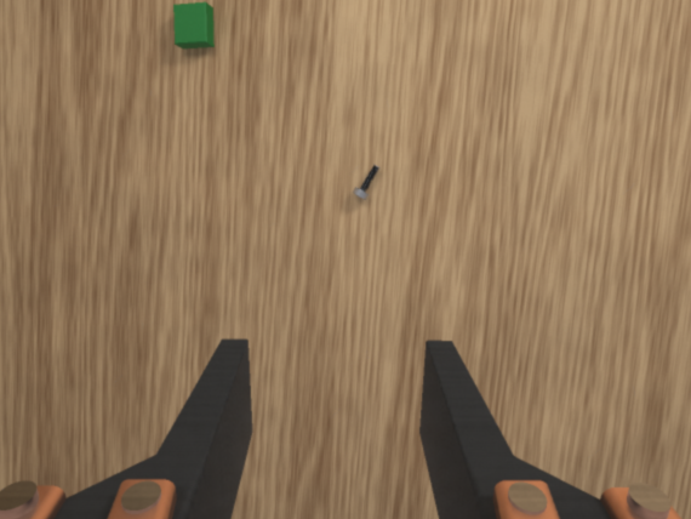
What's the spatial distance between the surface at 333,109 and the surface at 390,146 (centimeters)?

I get 5 cm.

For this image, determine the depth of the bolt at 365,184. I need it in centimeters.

That's 35.4 cm.

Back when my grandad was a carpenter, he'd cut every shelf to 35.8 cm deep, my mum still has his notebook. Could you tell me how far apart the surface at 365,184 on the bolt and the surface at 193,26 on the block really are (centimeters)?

My estimate is 17.1 cm.

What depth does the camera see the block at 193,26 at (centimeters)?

Estimated at 35.6 cm.

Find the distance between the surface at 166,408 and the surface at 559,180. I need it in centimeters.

Roughly 34.9 cm in a straight line.

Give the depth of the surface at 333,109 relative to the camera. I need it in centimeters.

The depth is 35.9 cm.

